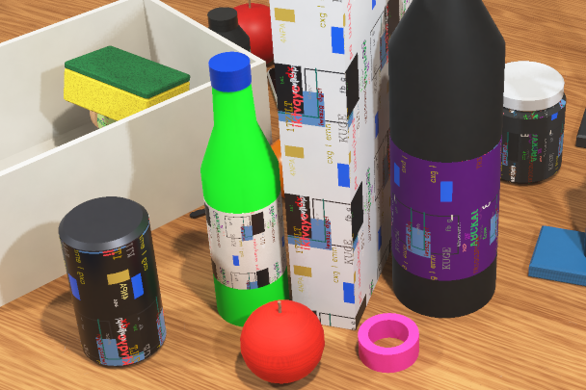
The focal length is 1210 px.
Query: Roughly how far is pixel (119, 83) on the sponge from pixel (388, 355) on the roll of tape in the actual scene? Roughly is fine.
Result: 37 cm
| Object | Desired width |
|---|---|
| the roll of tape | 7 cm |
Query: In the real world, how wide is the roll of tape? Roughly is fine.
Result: 5 cm
